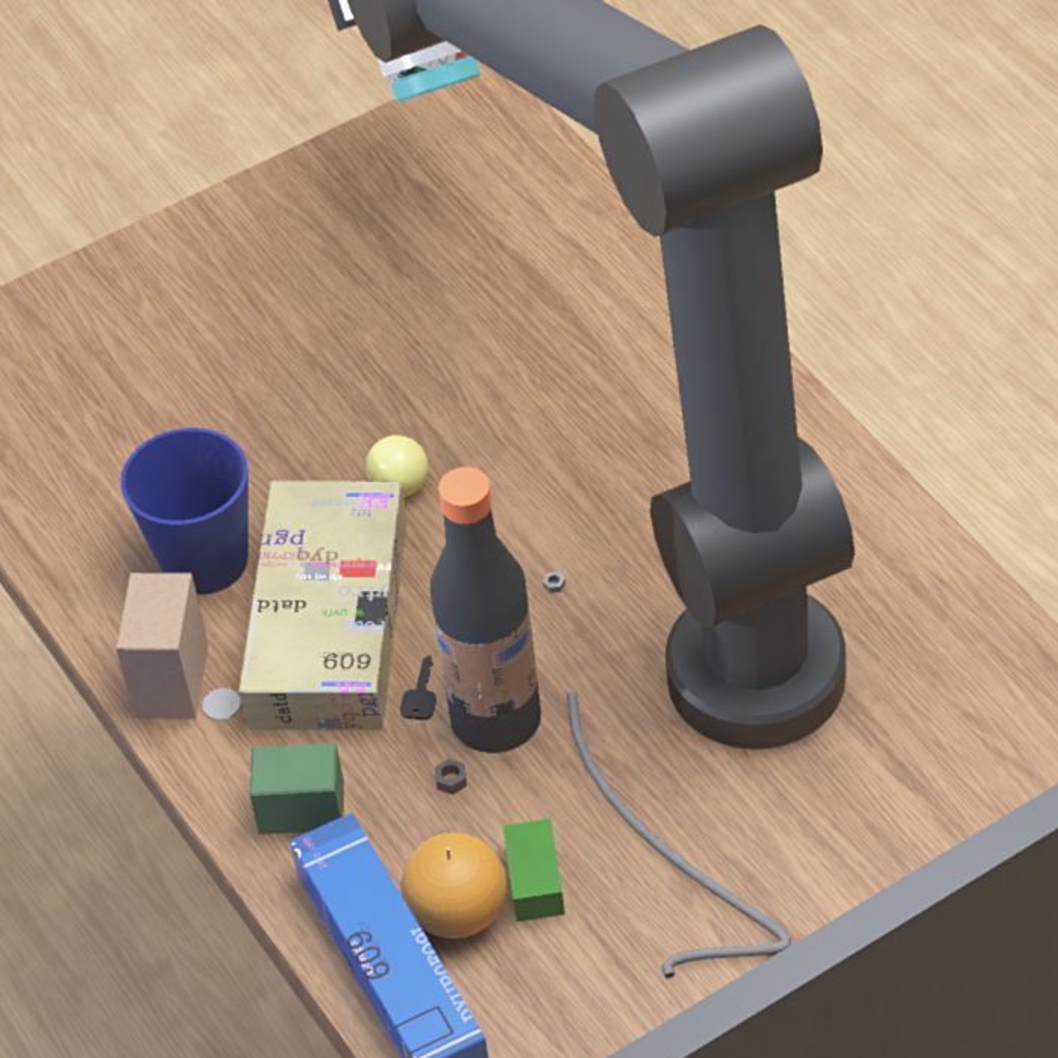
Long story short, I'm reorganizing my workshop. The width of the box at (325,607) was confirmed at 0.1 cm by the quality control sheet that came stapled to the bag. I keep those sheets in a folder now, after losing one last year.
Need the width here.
That 0.1 cm doesn't fit this picture. I'd estimate 0.1 meters.

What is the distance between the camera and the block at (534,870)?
about 2.02 meters

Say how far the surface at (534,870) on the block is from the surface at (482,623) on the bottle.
about 0.16 meters

